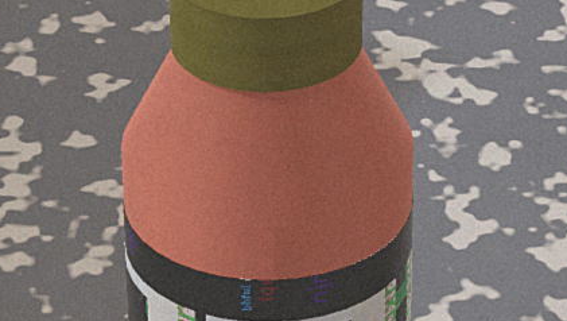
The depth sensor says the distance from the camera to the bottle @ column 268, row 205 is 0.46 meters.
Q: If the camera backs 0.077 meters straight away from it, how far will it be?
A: That would be 0.537 meters.
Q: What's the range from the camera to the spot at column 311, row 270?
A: It's 0.466 meters away.
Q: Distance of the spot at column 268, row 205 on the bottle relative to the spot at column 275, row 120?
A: 0.013 meters
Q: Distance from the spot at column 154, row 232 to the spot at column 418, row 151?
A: It comes to 0.148 meters.
